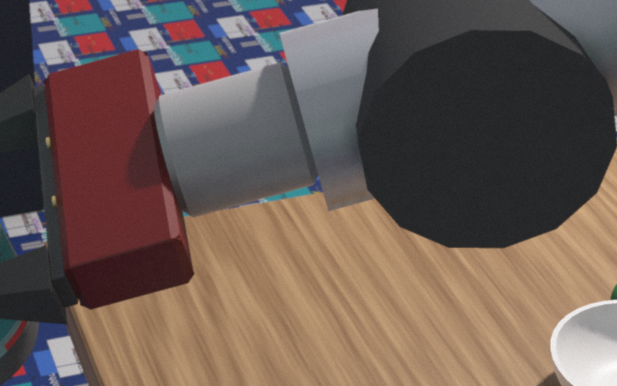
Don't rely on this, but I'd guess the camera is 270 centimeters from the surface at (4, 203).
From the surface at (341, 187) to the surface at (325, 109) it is 3.4 centimeters.
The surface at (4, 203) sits 229.4 centimeters from the camera.
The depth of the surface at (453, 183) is 61.1 centimeters.
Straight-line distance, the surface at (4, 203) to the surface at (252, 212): 129.7 centimeters.
